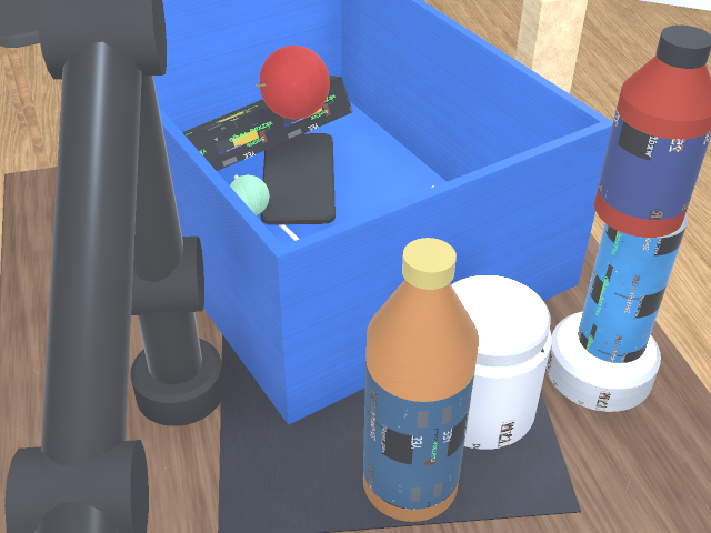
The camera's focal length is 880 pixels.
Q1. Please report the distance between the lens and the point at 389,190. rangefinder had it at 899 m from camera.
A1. Roughly 899 millimetres. The 899 m figure must have the wrong number or unit.

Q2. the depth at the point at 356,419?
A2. around 682 millimetres

